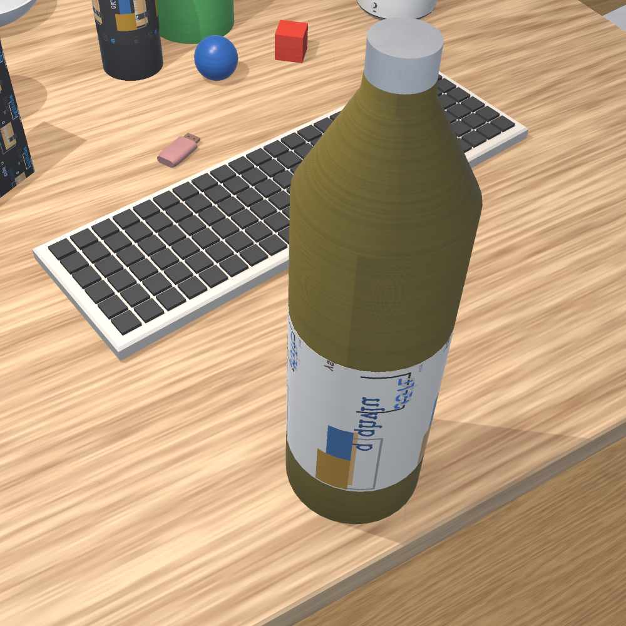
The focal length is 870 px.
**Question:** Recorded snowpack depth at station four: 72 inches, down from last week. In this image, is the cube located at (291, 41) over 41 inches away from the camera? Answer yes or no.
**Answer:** no

